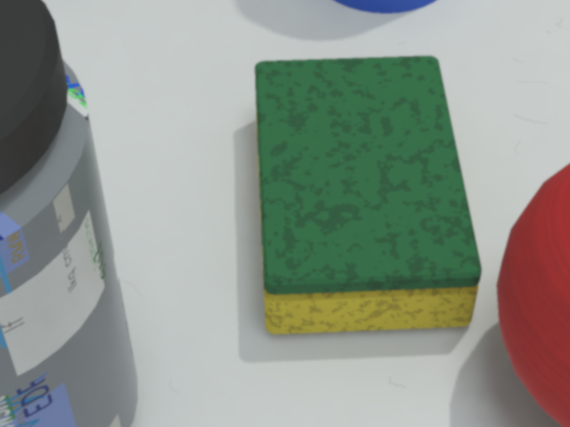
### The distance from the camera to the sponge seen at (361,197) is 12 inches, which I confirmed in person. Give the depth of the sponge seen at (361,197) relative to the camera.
12 inches, as you mentioned.

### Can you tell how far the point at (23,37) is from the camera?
The camera is 7.9 inches from the point at (23,37).

